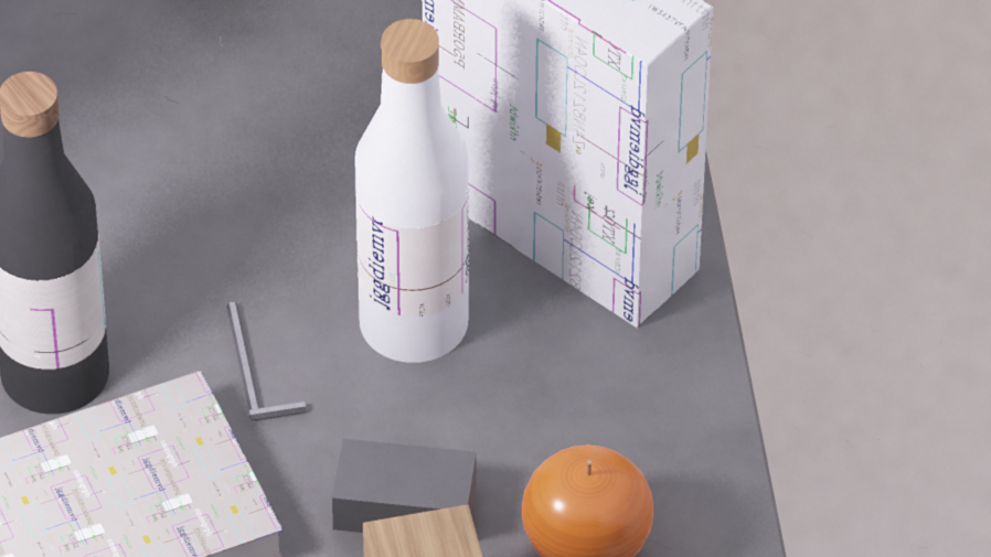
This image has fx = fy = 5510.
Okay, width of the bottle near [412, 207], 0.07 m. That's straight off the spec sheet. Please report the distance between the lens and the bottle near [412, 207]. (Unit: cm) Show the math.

Real size ~ 7.0 cm (your figure)
Edges: (357, 190), (467, 190)
Size in pixels = 467 - 357 = 110 px
Depth = focal length * real size / size in pixels = 5510 * 7.0 / 110 = 350.6 cm
